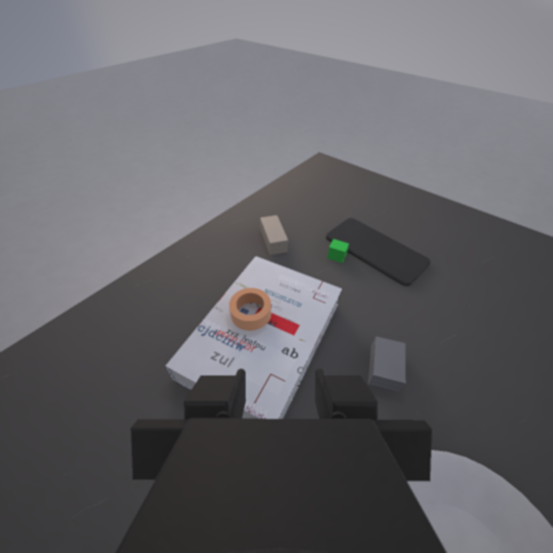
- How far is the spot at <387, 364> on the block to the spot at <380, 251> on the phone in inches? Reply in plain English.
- Taking depth into account, the spot at <387, 364> on the block and the spot at <380, 251> on the phone are 8 inches apart.
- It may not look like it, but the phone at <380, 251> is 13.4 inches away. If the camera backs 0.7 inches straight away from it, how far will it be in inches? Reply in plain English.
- That would be 14.1 inches.
